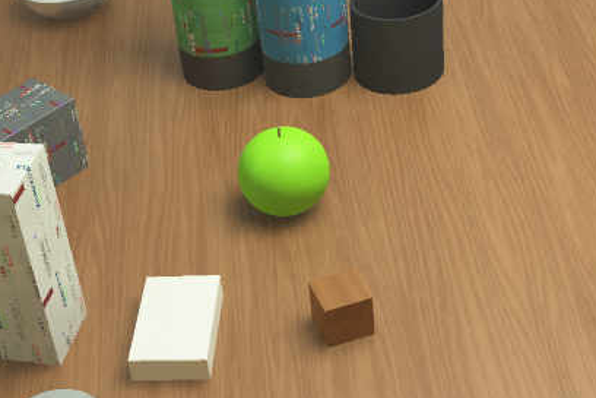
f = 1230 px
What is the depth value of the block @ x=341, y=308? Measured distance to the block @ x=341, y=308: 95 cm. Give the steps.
Distance ≈ 95.0 cm (given)
There's nothing to calculate: the depth is 95.0 cm.
